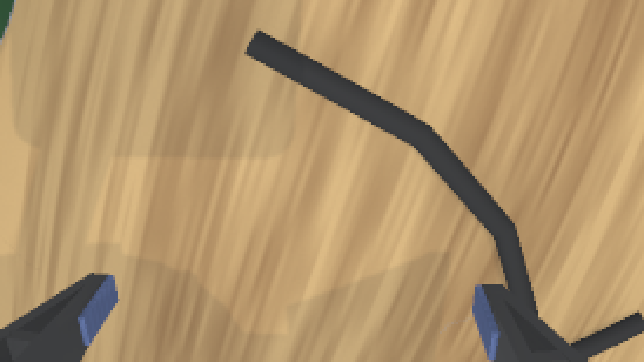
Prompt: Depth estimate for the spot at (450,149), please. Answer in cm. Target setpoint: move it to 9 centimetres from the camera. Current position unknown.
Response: 11.8

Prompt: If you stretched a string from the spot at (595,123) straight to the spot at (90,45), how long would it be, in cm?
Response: 11

